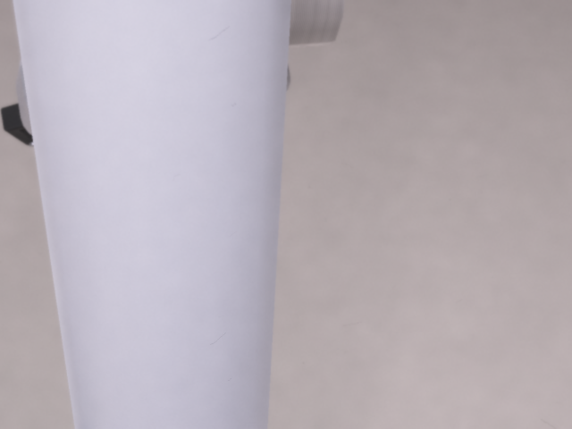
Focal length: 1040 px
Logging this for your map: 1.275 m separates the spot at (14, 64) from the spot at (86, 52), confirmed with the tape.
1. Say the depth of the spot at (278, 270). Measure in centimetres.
95.1 centimeters
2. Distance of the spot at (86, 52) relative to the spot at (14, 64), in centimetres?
127.5 centimeters
